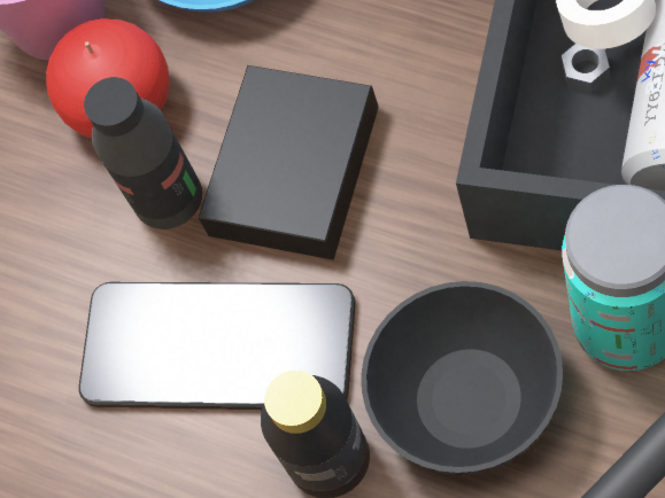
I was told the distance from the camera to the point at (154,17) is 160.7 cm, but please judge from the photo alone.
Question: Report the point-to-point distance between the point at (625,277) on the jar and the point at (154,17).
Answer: about 39.8 cm

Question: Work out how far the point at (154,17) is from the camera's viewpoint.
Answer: about 117.8 cm

